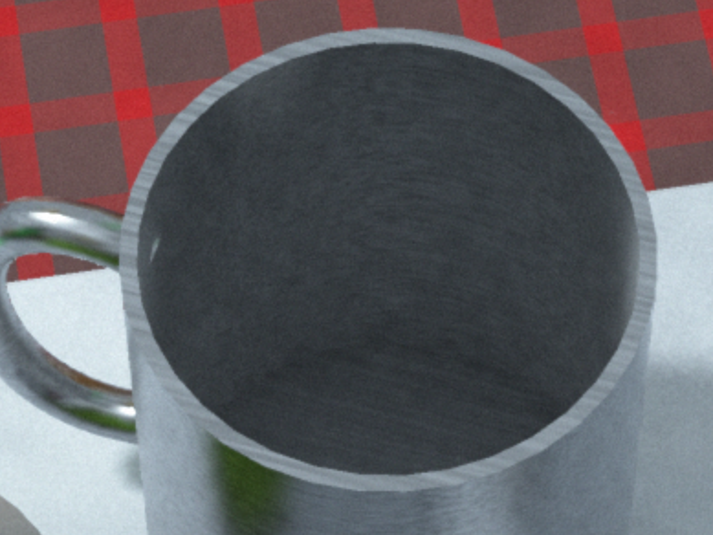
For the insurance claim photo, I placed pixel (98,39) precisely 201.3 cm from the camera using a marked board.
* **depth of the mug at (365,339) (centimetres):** 87.1
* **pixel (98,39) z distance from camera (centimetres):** 201.3
